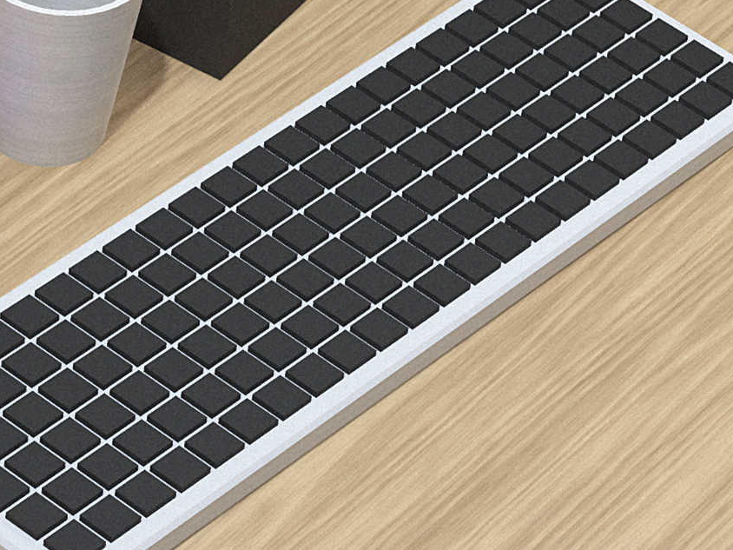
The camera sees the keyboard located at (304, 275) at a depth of 6 ft.
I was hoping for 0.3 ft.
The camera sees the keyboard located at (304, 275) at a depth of 6 ft.
